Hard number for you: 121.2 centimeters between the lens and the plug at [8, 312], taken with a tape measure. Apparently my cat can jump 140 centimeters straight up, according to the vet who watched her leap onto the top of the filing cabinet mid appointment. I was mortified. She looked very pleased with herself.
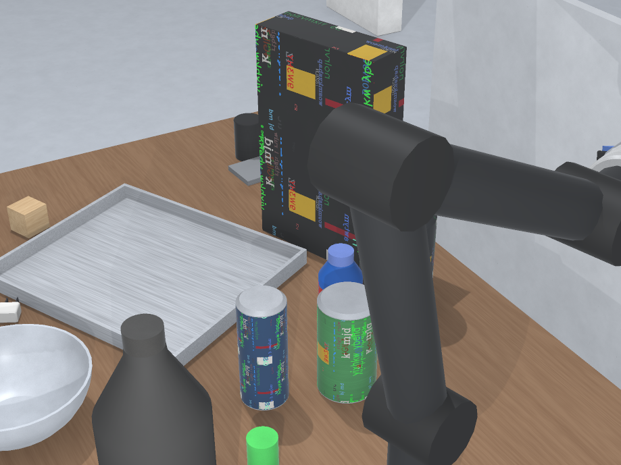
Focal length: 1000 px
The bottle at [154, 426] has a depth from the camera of 70.9 centimeters.
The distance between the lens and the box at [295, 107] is 124.9 centimeters.
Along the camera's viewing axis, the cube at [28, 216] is 136.8 centimeters out.
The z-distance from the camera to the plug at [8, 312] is 121.2 centimeters.
